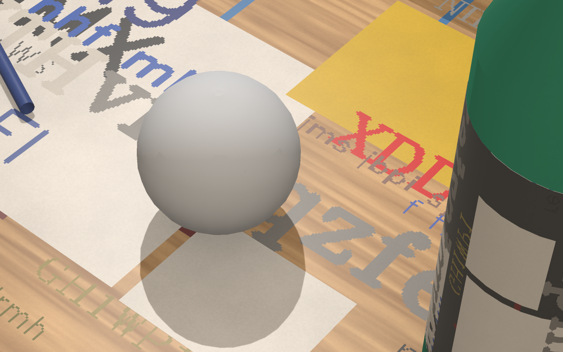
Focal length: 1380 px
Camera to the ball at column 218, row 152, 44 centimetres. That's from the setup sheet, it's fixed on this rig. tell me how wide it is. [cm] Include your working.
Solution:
Depth: about 44.0 cm (your figure)
Edges: (137, 152), (300, 152)
Apparent size = 300 - 137 = 163 px
True size = depth * apparent size / focal length = 44.0 * 163 / 1380 = 5.2 cm
